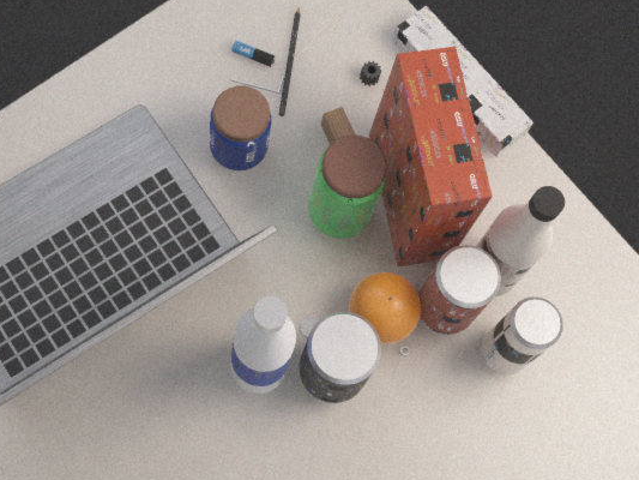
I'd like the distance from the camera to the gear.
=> 138.2 cm.
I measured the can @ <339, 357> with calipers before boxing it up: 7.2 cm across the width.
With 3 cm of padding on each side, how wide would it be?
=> 13.2 cm.
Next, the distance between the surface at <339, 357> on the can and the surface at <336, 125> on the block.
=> 29.4 cm.
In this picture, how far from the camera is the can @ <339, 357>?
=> 118.4 cm.
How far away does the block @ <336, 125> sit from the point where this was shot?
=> 135.3 cm.
